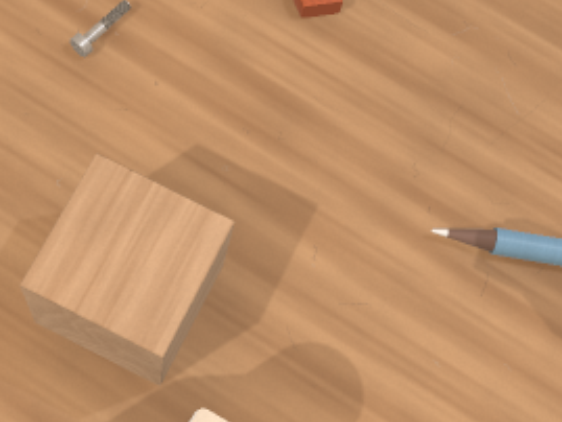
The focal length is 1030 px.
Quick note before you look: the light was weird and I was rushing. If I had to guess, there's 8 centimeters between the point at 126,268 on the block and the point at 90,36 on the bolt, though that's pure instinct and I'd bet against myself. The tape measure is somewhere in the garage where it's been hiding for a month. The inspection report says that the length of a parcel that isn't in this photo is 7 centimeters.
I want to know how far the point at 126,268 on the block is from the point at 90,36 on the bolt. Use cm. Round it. 10 centimeters
